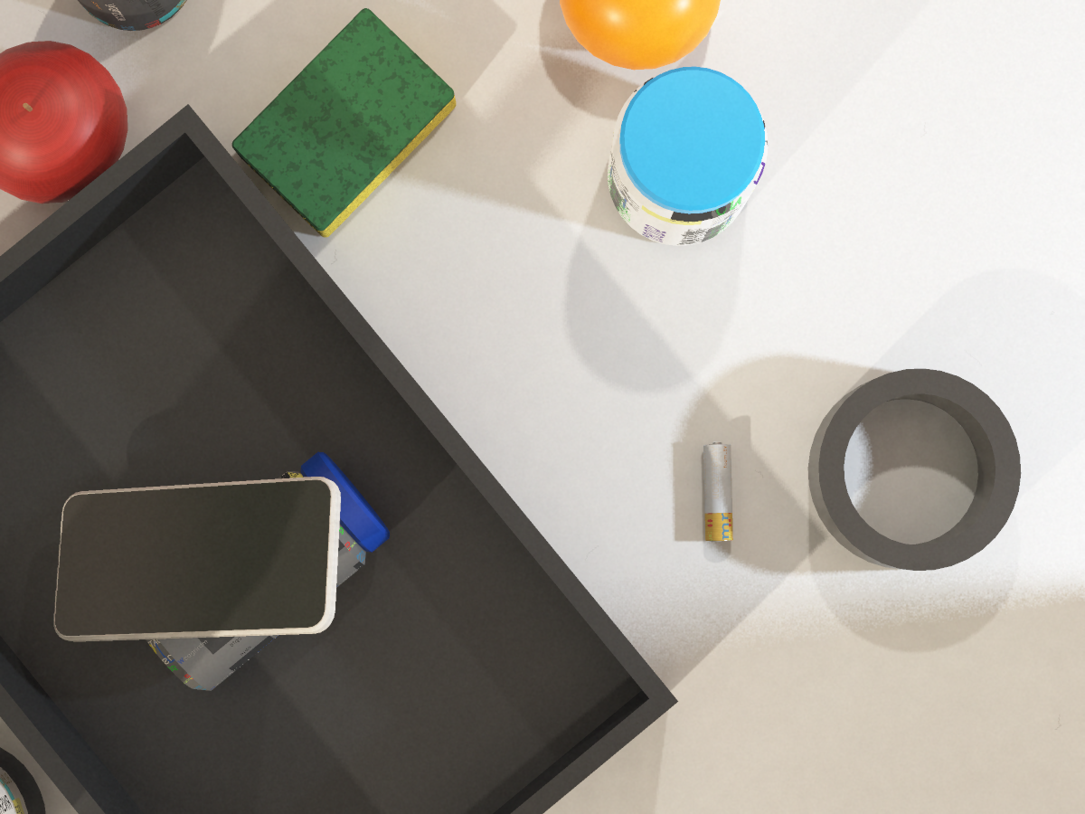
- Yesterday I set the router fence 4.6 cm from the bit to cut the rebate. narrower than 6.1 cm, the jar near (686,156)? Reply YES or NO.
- NO.
